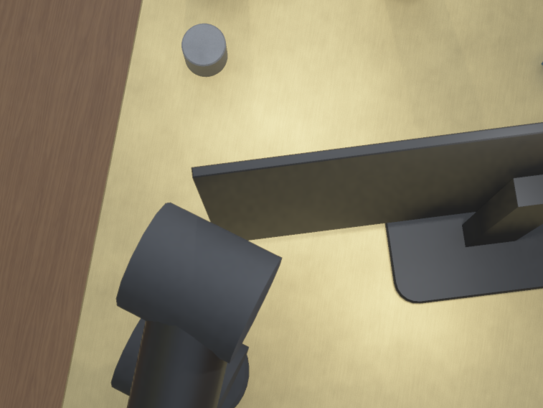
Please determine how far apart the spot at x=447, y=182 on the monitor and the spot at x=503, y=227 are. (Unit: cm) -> Close to 16.3 cm.
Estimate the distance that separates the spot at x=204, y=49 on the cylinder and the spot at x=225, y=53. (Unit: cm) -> Somewhere around 2.6 cm.
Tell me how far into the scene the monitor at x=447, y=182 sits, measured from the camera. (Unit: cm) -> 93.7 cm.
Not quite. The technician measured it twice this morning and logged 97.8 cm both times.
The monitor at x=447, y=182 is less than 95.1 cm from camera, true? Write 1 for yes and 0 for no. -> 0
